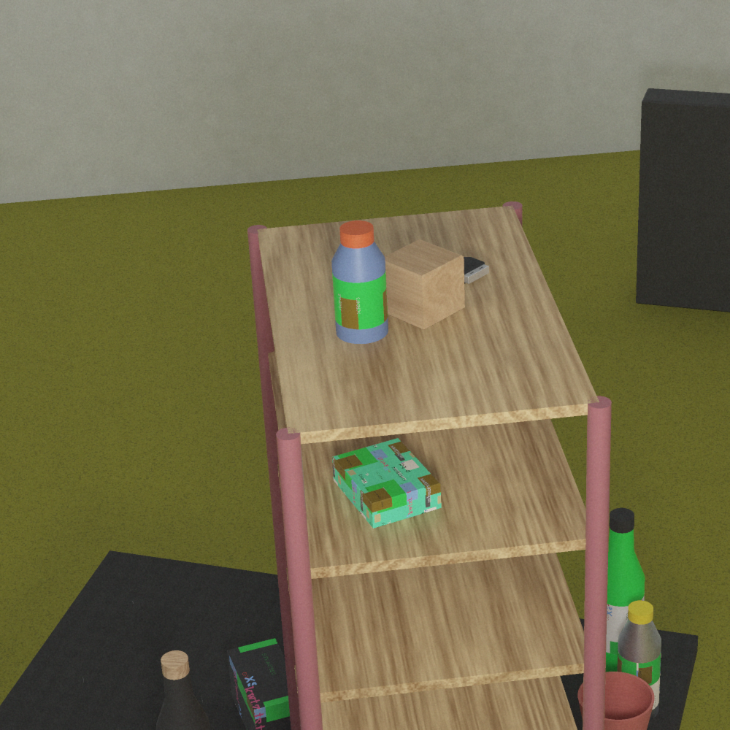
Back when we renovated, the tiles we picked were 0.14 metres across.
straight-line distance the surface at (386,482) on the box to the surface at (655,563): 2.03 metres
